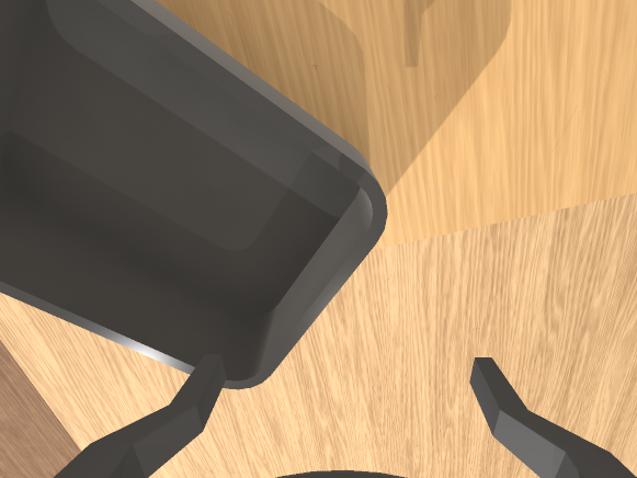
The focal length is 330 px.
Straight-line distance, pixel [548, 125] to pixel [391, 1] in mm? They're about 112mm apart.
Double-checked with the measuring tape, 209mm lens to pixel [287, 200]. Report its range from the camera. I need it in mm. It's 209mm, as stated.
